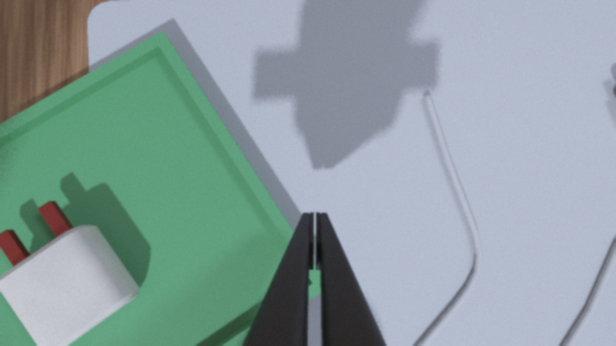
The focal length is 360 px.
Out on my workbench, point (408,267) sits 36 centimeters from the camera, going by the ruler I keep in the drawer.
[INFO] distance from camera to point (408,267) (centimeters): 36
